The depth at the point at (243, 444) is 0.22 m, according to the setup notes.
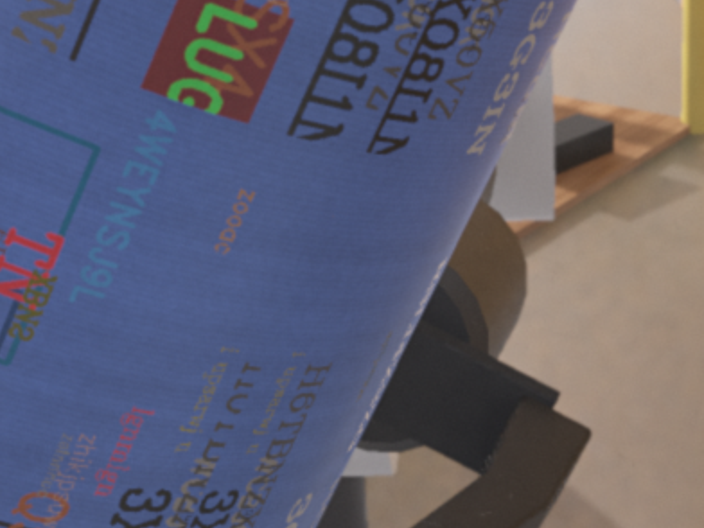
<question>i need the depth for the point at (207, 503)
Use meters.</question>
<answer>Along the camera's viewing axis, the point at (207, 503) is 0.222 m out.</answer>
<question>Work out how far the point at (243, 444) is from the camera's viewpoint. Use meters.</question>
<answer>In camera coordinates, the point at (243, 444) has a depth of 0.22 m.</answer>
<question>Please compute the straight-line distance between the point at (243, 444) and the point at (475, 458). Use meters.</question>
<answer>Between the point at (243, 444) and the point at (475, 458), the distance is 0.217 m.</answer>
